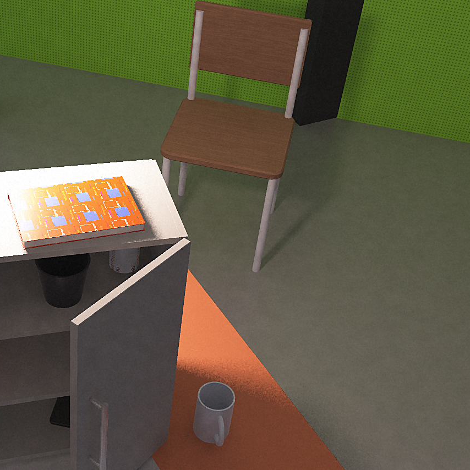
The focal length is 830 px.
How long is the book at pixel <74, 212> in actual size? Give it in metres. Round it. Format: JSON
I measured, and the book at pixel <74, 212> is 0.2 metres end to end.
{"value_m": 0.2}
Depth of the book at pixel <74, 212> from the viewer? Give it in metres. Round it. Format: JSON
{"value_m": 1.4}
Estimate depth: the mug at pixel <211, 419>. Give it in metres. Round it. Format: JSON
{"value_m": 1.6}
